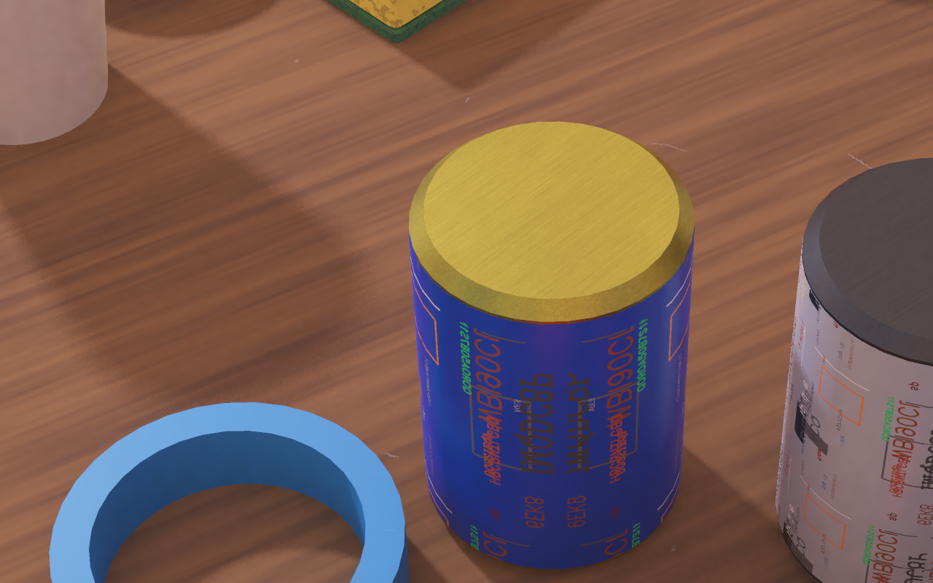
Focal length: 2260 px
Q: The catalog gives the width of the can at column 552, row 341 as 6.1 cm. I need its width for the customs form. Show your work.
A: True size = 6.1 cm, as given
There's nothing to calculate: the width is 6.1 cm.
